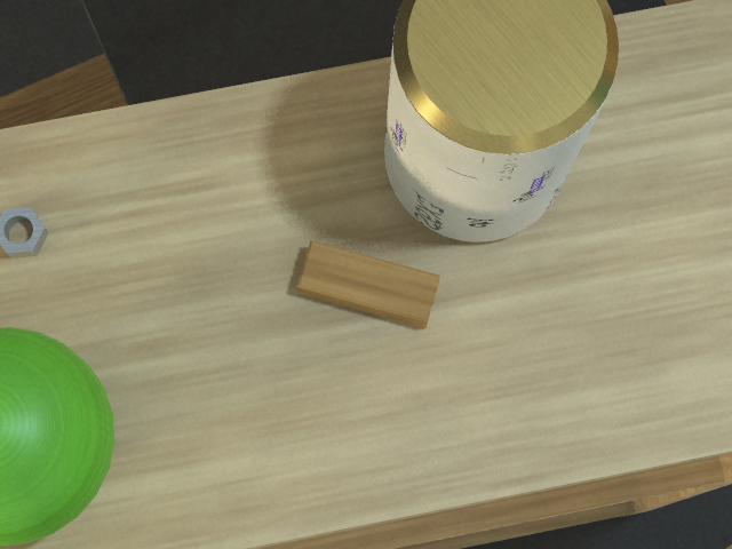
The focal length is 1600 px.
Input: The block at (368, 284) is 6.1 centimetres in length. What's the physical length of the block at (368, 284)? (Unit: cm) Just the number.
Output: 6.1
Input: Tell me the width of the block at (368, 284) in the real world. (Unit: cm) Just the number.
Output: 2.4
